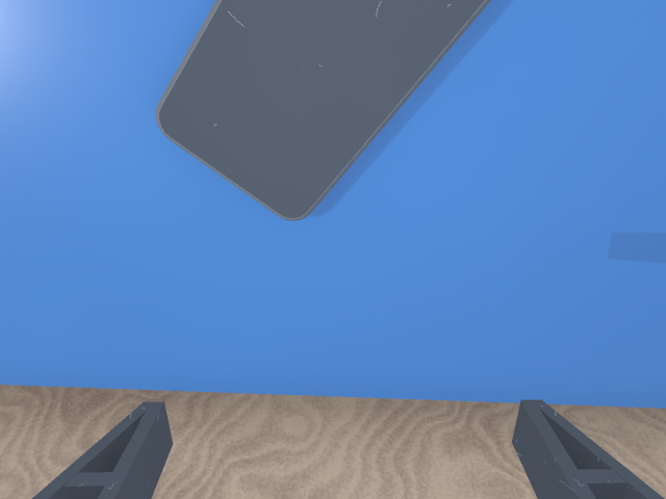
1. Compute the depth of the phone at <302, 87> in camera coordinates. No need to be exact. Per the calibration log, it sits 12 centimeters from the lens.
12 centimeters
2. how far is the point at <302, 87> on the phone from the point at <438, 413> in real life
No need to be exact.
15 centimeters
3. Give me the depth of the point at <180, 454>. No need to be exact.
18 centimeters
